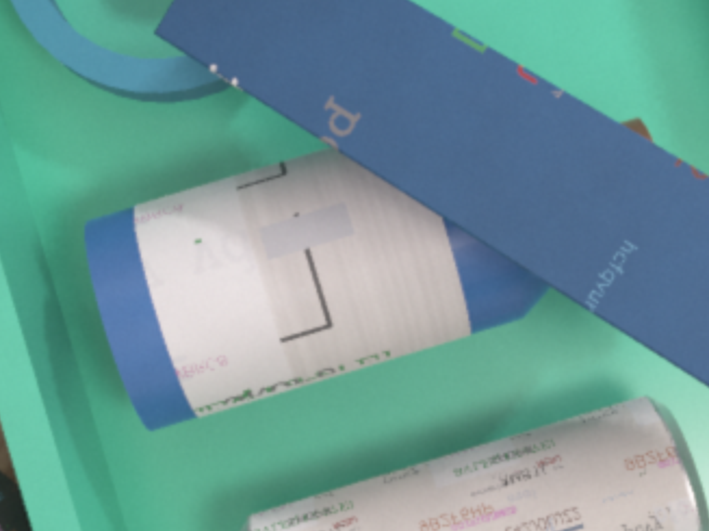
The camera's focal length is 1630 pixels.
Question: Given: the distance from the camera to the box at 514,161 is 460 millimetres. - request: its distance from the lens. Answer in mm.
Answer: 460

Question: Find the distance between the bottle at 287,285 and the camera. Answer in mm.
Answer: 507

